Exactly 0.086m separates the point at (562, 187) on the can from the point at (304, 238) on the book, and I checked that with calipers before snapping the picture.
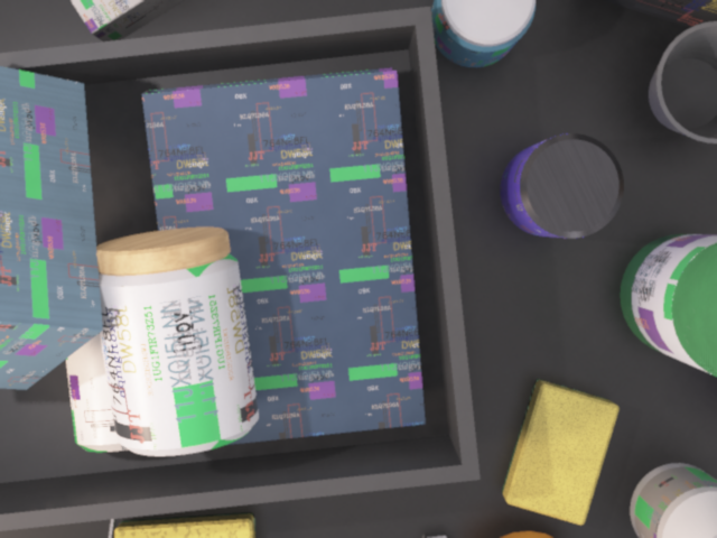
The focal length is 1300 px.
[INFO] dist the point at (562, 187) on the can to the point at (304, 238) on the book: 0.086m.
